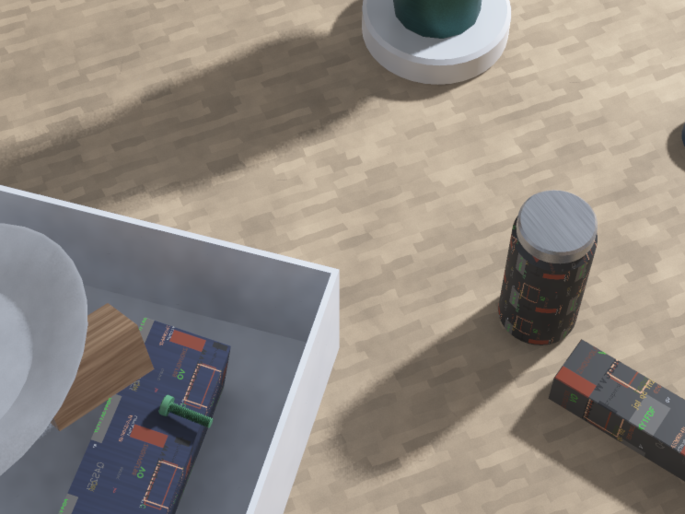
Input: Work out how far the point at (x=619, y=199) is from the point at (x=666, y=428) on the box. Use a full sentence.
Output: The distance from the point at (x=666, y=428) on the box to the point at (x=619, y=199) is 25 centimetres.
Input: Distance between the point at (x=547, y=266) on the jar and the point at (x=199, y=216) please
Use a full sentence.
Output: Measured in 3D, the distance from the point at (x=547, y=266) on the jar to the point at (x=199, y=216) is 33 centimetres.
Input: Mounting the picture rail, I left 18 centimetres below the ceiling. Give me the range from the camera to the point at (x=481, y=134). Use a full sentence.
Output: The camera sees the point at (x=481, y=134) at a depth of 128 centimetres.
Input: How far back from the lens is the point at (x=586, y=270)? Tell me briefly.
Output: The camera depth at the point at (x=586, y=270) is 108 centimetres.
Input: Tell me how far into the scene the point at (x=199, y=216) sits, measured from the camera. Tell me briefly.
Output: The depth of the point at (x=199, y=216) is 123 centimetres.
